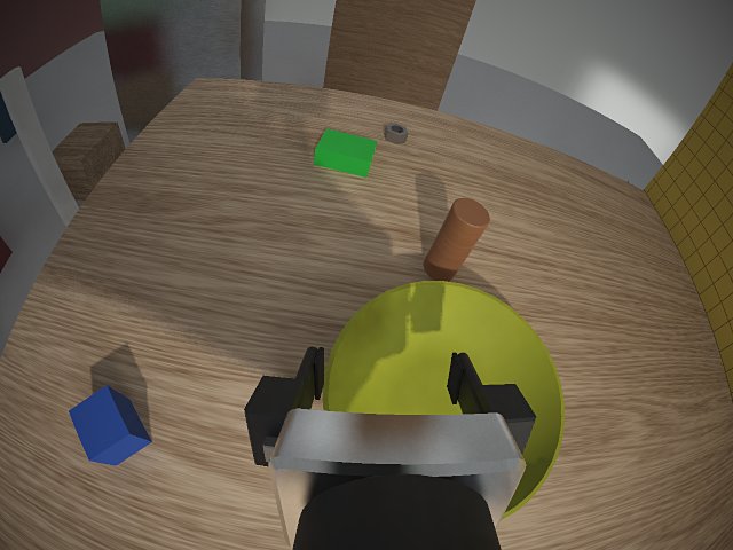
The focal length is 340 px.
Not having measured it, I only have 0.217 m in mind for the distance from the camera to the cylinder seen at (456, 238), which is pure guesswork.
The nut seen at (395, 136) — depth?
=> 0.376 m
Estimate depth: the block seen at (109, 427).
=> 0.135 m
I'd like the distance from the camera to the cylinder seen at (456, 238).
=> 0.235 m
